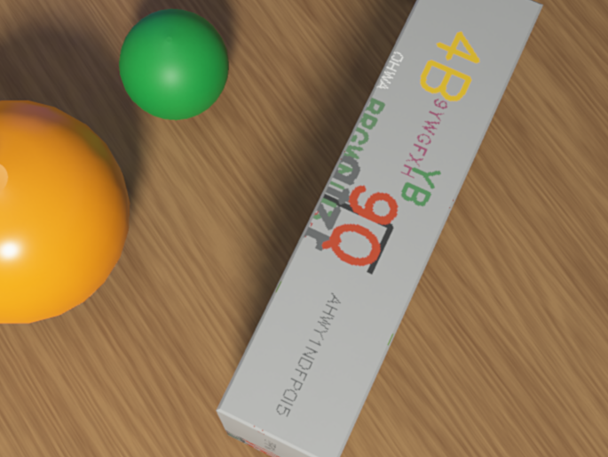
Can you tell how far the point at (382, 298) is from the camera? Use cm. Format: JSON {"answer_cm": 28.7}
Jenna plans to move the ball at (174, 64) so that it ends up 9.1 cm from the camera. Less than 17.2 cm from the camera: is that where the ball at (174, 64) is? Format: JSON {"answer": false}
